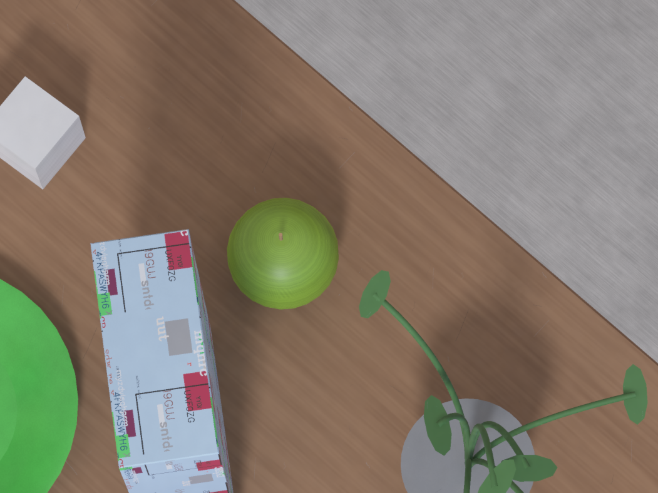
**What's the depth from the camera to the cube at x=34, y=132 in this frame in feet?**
About 7 feet.

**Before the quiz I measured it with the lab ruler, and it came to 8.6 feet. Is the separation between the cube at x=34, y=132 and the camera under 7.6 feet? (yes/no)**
no

